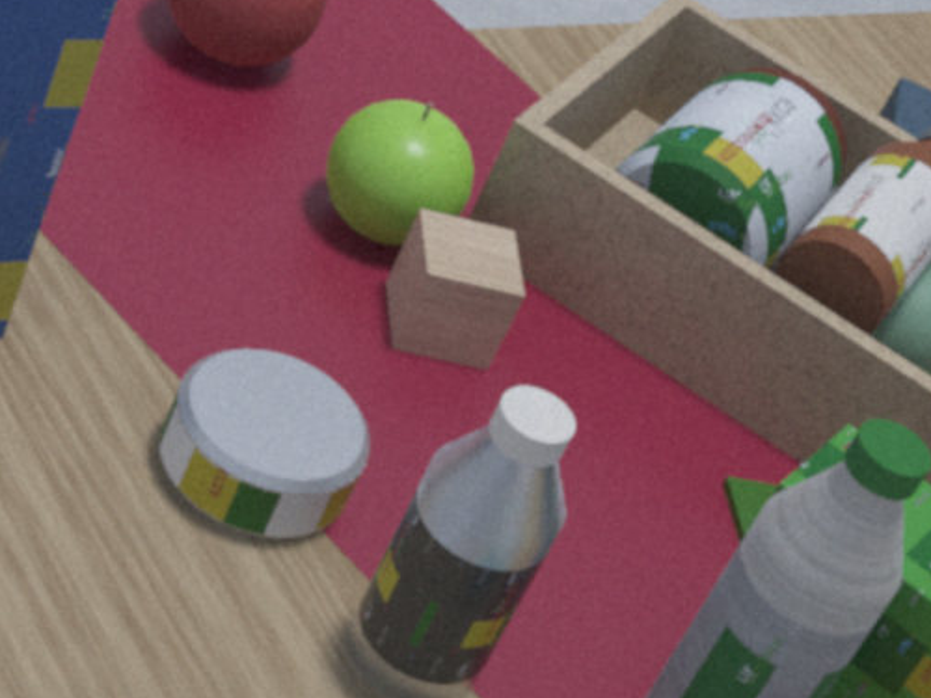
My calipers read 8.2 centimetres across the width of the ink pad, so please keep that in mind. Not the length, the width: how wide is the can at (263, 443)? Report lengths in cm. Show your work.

Depth ≈ 104.7 cm
Endpoints: (172, 407), (356, 480)
Size in pixels = √((356 − 172)² + (480 − 407)²) = 198 px
Focal length ≈ 2520 px
Physical size = depth × size in pixels ÷ focal length = 104.7 × 198 ÷ 2520 = 8.2 cm
